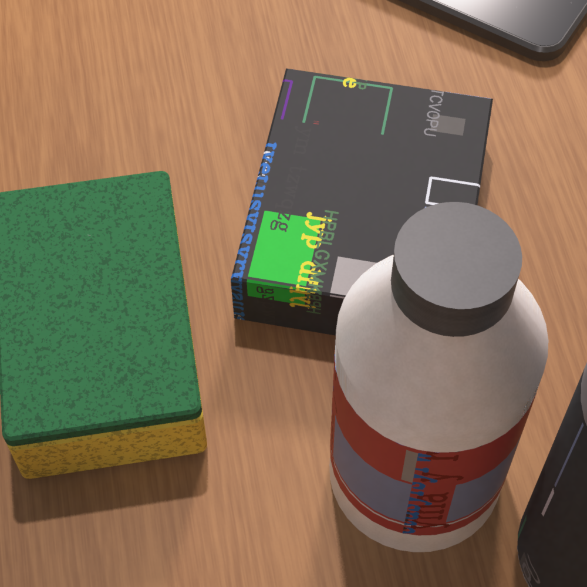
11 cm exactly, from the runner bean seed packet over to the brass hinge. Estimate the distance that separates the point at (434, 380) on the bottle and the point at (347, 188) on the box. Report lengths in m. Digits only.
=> 0.135
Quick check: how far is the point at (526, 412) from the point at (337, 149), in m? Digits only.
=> 0.141
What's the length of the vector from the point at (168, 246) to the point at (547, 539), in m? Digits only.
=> 0.153
